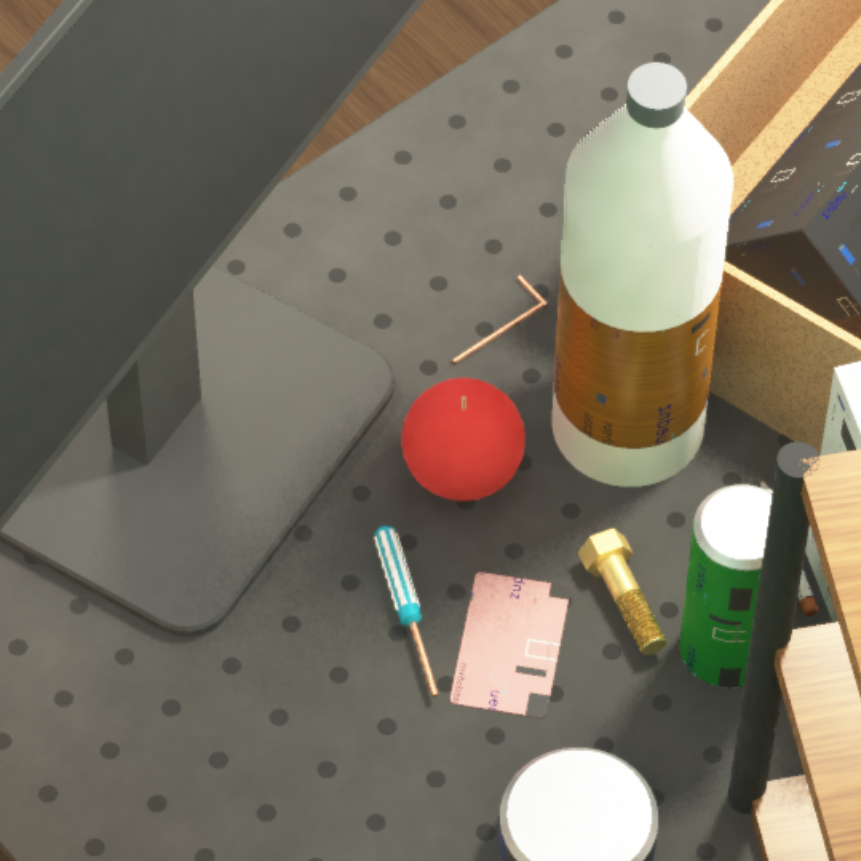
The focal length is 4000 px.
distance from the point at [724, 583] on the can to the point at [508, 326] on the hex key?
0.9 feet
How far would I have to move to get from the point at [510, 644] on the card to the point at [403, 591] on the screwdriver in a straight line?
0.2 feet
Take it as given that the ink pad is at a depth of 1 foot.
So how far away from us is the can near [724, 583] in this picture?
7 feet
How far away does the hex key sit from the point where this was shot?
7.7 feet
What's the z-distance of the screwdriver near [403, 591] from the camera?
7.3 feet
